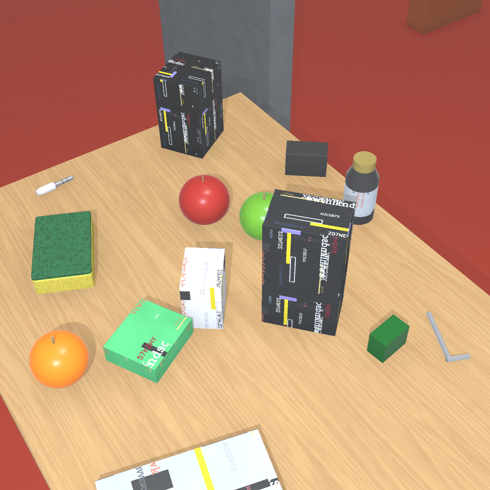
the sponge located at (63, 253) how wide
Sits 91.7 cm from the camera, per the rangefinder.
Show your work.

Depth ~ 91.7 cm (given)
Edge pixels: (32, 253), (94, 251)
Span in the image = sqrt((94 - 32)**2 + (253 - 251)**2) = 62 px
Focal length ~ 720 px
Physical span = depth * span in the image / focal length = 91.7 * 62 / 720 = 7.9 cm
